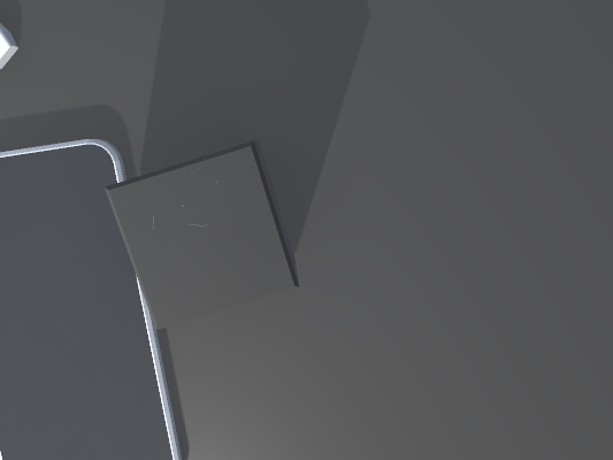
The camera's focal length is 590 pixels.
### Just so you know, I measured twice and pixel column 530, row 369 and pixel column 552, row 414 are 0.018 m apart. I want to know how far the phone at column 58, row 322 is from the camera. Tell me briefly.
The distance between the lens and the phone at column 58, row 322 is 0.179 m.

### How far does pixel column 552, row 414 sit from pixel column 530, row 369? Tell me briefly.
Between pixel column 530, row 369 and pixel column 552, row 414, the distance is 0.018 m.

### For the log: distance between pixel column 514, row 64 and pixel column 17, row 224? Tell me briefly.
As the crow flies, pixel column 514, row 64 to pixel column 17, row 224 is 0.155 m.

